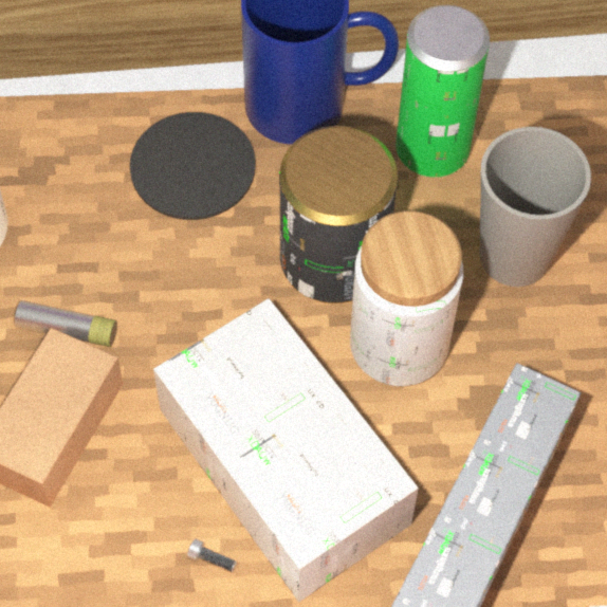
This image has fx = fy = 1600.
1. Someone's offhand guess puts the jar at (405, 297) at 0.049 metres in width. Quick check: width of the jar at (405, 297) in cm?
6.3 cm.
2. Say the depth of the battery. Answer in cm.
104.3 cm.
